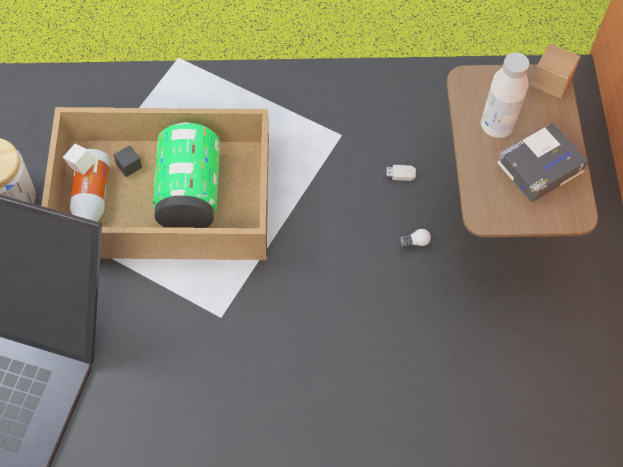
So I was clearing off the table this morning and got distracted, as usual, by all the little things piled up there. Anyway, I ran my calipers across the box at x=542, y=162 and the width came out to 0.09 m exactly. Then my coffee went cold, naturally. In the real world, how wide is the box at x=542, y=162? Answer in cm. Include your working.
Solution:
Real span = 9.0 cm (given)
So the width is 9.0 cm.
